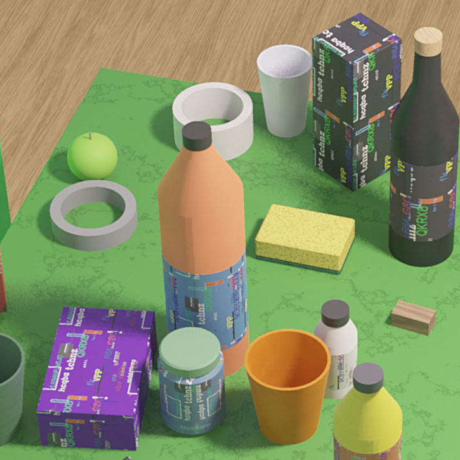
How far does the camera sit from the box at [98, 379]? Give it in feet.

7.1 feet.

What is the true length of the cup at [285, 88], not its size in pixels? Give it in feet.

0.4 feet.

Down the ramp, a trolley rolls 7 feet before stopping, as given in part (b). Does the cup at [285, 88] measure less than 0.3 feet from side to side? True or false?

True.

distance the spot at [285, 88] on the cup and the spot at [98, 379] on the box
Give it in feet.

1.6 feet.

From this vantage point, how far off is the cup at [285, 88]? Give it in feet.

8.2 feet.

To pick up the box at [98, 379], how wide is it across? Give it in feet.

0.4 feet.

